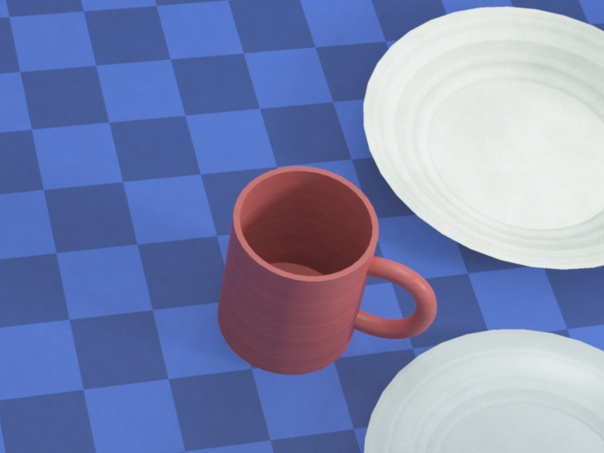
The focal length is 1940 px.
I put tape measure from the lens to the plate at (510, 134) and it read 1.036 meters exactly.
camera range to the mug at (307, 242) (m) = 0.948
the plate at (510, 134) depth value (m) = 1.036
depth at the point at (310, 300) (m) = 0.879
